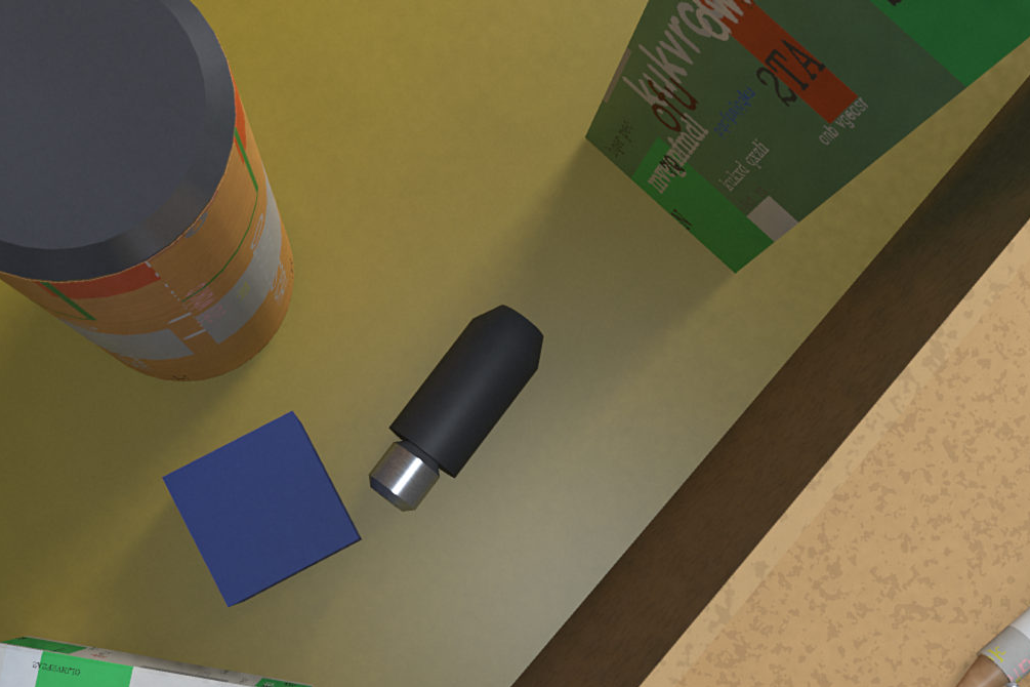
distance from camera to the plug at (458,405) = 32 centimetres.
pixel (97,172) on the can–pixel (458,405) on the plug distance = 13.1 centimetres.
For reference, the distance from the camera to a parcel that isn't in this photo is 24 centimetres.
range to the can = 20.6 centimetres.
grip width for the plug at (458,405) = 1.9 centimetres.
